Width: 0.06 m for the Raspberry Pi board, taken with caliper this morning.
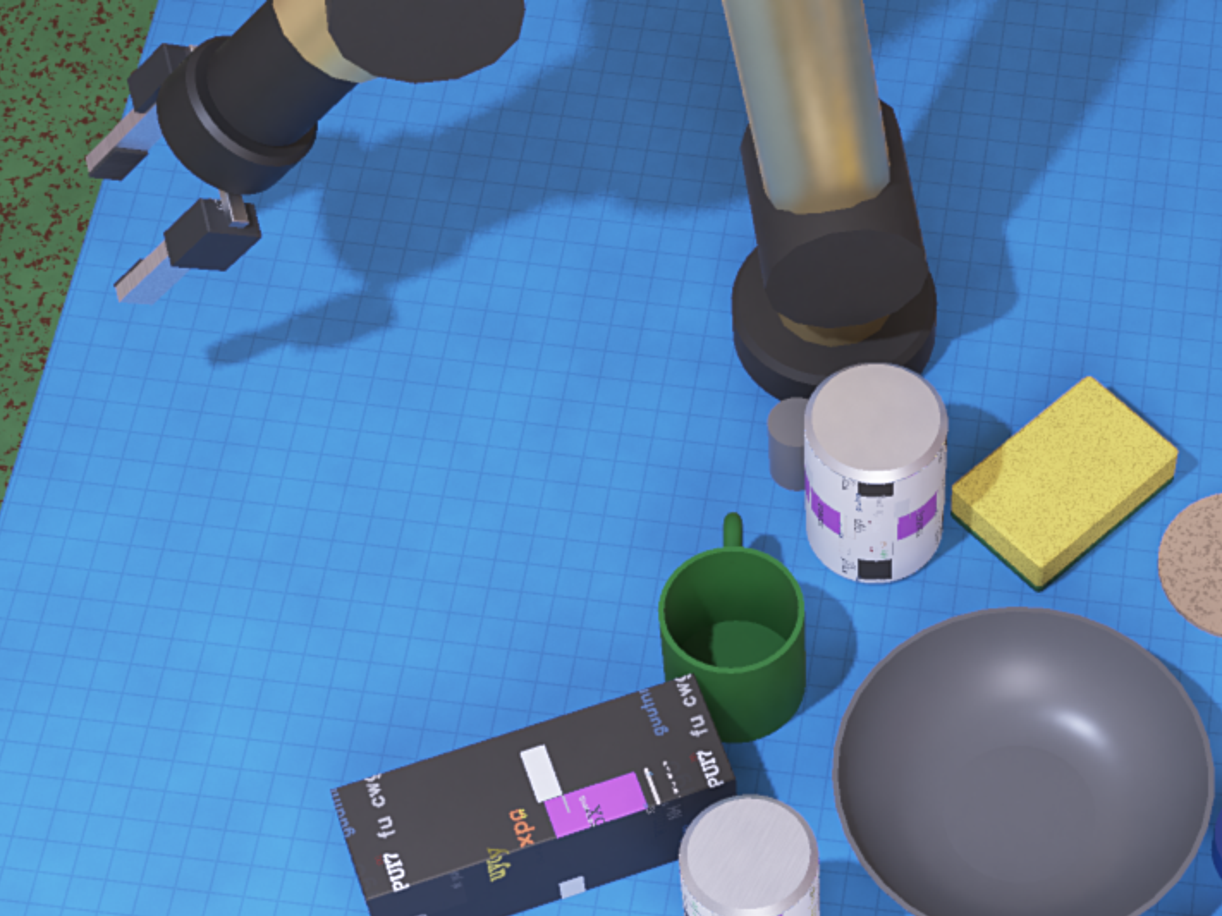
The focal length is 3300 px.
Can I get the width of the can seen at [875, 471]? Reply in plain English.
Something like 0.07 m.
